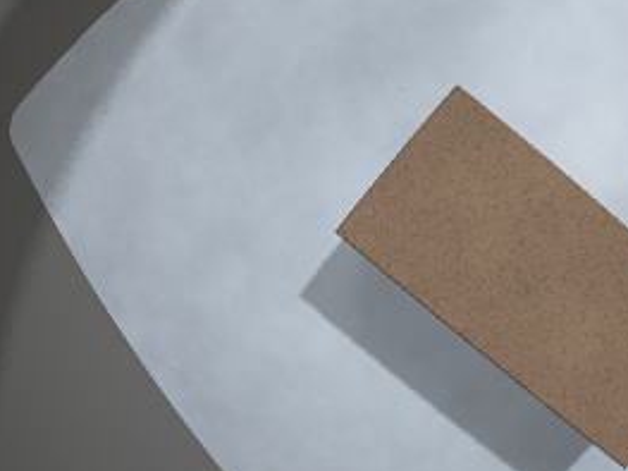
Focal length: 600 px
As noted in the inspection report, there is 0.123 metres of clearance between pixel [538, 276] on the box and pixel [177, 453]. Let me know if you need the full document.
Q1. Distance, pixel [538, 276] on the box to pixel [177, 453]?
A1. Straight line: 0.123 metres.

